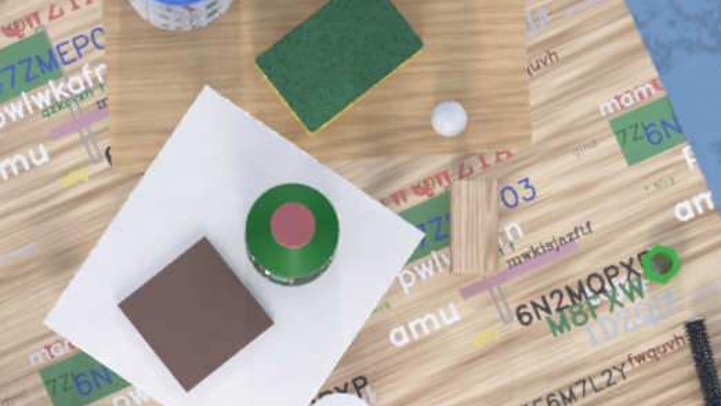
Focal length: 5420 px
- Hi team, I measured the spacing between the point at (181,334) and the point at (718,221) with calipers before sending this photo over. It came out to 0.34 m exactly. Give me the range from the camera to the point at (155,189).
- 2.85 m
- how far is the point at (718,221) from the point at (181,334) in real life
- 0.34 m
